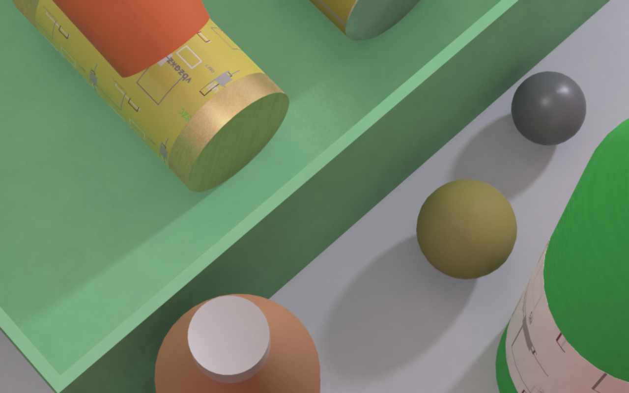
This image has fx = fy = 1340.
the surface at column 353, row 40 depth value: 73.4 centimetres
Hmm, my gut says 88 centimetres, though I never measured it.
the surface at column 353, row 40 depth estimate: 73.4 centimetres
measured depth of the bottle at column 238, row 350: 49.1 centimetres
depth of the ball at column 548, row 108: 70.1 centimetres
